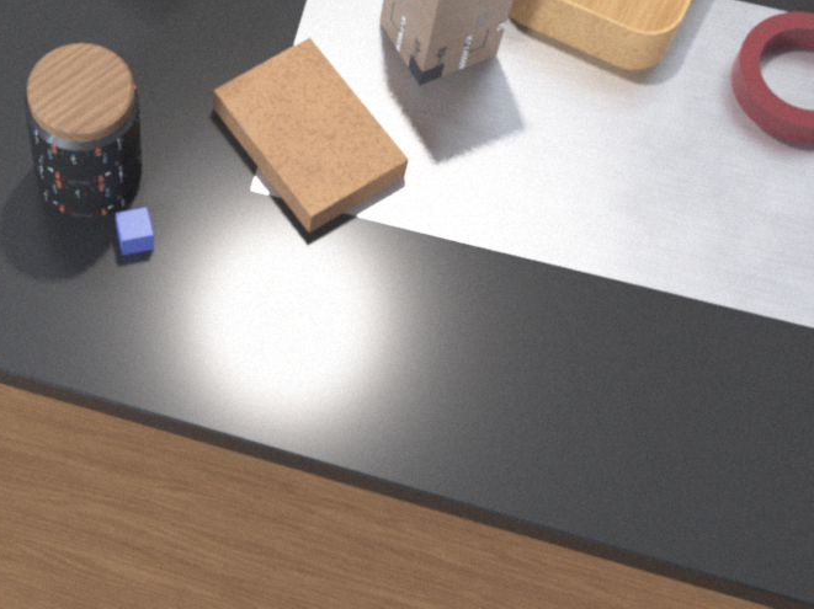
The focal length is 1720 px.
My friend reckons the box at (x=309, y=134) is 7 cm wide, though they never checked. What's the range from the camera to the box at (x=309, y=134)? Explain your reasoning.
Physical span: about 9.5 cm
Edges: (262, 169), (357, 96)
Span in pixels = sqrt((357 - 262)^2 + (169 - 96)^2) = 120 px
Distance from the camera = focal length * physical span / span in pixels = 1720 * 9.5 / 120 = 136.2 cm
